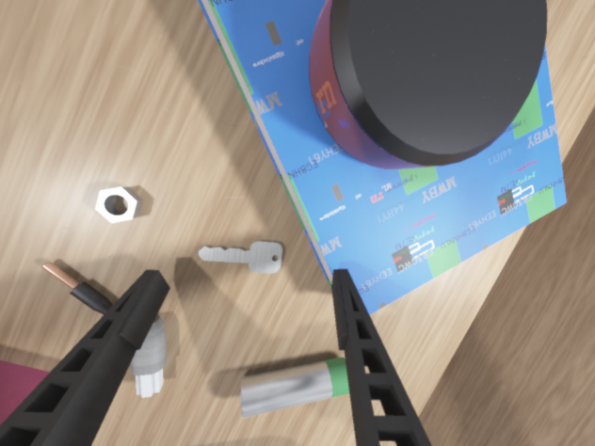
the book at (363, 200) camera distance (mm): 119
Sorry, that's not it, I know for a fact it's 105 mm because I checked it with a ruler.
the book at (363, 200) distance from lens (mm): 105
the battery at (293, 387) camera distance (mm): 126
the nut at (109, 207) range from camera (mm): 103
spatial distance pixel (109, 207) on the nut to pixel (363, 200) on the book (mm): 113
